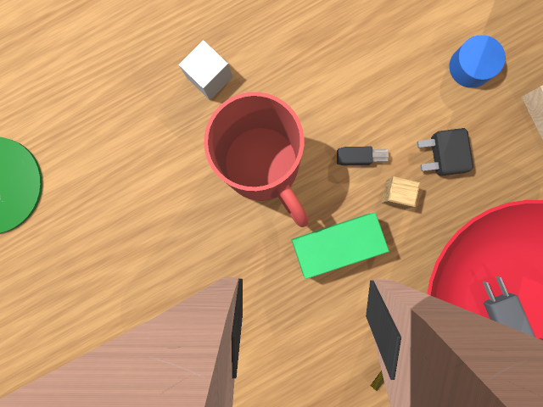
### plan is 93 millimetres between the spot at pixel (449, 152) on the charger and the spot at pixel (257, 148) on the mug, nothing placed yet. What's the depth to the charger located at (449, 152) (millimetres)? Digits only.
349

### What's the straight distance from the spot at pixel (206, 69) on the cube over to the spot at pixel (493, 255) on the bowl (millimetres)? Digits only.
313

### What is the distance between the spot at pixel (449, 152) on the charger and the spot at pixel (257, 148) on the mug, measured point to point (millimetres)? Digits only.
175

